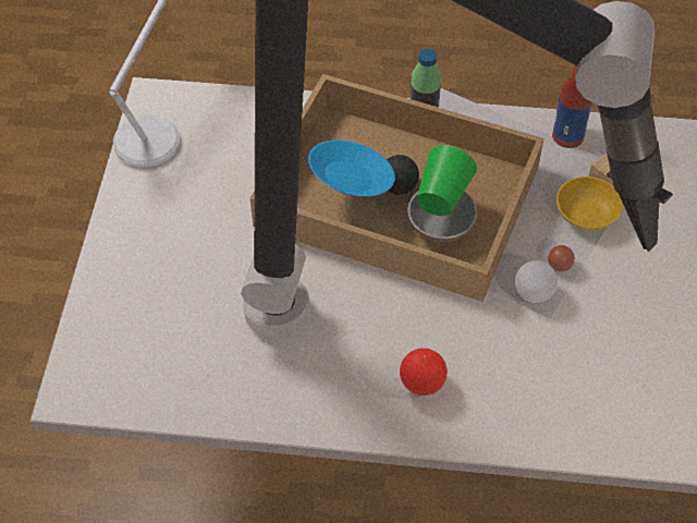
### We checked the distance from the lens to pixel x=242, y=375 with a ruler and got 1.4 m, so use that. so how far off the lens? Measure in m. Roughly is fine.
The depth is 1.4 m.

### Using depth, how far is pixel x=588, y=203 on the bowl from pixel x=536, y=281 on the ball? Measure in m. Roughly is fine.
It comes to 0.2 m.

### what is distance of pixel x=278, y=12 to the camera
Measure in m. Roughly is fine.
That's 1 m.

